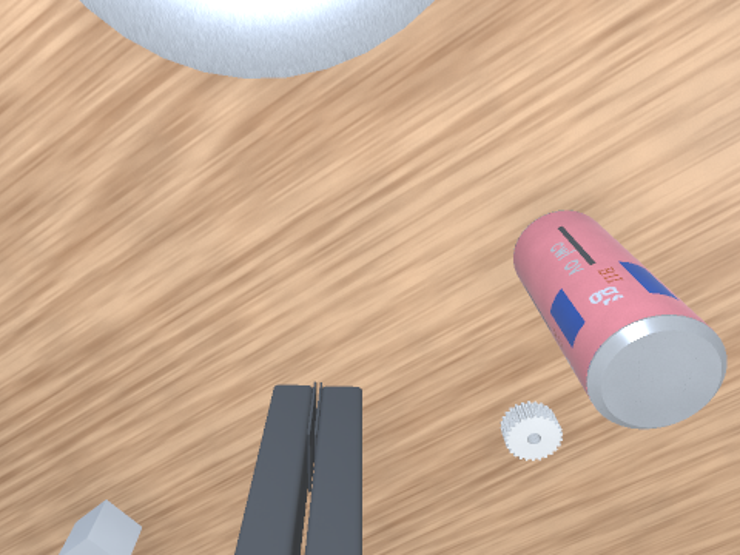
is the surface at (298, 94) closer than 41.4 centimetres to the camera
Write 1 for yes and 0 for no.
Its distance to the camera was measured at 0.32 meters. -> 1
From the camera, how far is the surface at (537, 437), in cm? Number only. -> 40.2
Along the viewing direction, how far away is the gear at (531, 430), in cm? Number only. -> 39.4
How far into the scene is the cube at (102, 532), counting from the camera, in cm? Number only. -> 41.3
